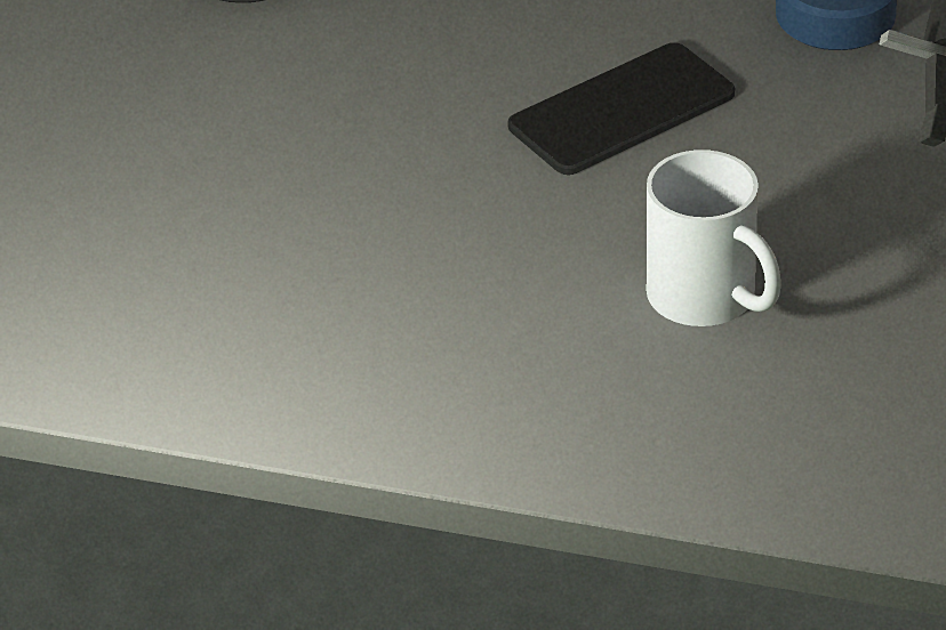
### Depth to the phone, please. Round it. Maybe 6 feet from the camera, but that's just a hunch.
Approx. 8 feet

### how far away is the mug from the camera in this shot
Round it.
Approx. 7 feet

